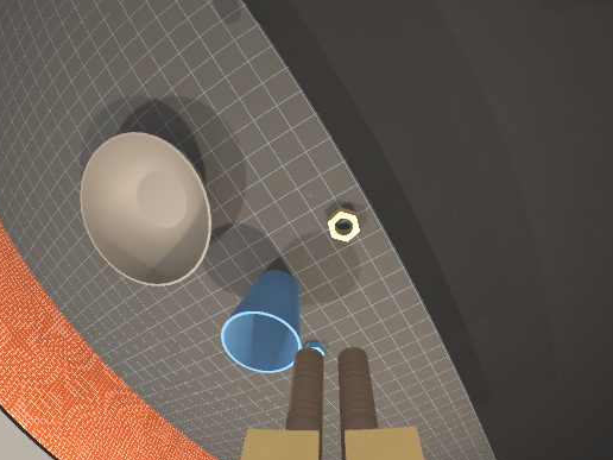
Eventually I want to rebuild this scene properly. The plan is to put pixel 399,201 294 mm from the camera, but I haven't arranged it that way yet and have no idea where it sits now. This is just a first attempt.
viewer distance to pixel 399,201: 986 mm.
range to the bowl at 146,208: 387 mm.
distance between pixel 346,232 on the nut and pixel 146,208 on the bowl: 256 mm.
